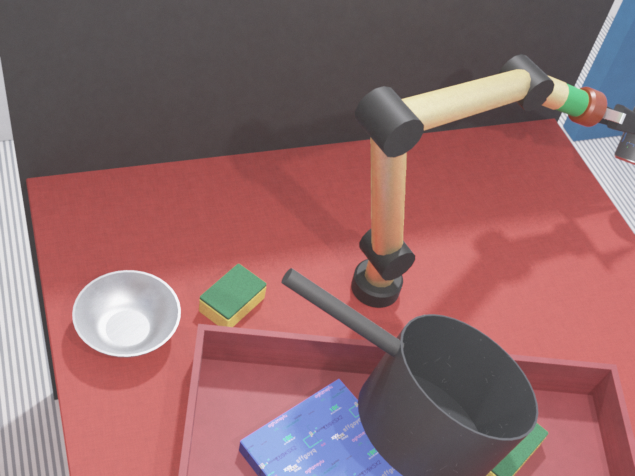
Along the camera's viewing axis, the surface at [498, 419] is 45.8 in out.
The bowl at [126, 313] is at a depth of 50.2 in.
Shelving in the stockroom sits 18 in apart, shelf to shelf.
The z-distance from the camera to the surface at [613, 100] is 106.4 in.
